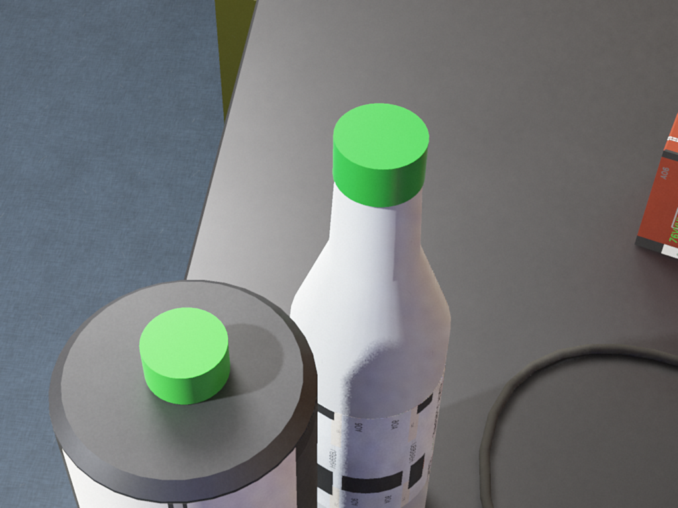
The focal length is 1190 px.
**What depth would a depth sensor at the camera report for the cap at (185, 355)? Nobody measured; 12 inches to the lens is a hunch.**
About 12.4 inches from the camera.

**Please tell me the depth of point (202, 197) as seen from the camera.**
Approximately 71 inches.

